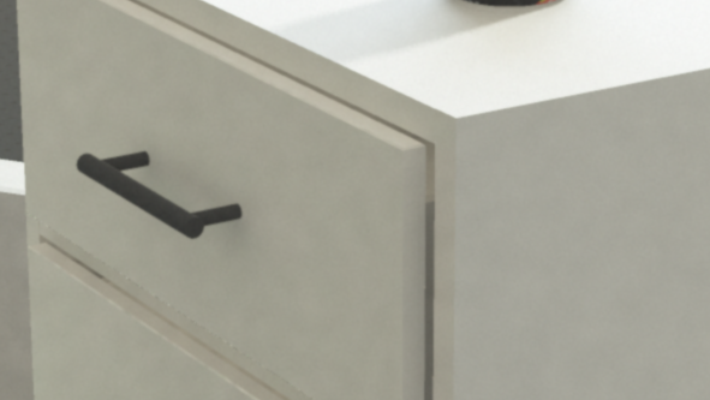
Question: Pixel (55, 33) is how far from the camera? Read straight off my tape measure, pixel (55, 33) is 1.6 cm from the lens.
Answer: Roughly 1.6 metres. The 1.6 cm figure must have the wrong number or unit.

